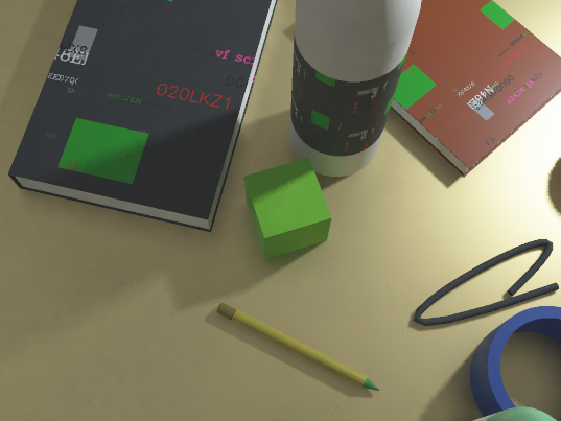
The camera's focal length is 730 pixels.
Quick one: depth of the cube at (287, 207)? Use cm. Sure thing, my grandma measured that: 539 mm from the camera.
53.9
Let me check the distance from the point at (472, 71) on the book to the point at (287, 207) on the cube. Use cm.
21.2
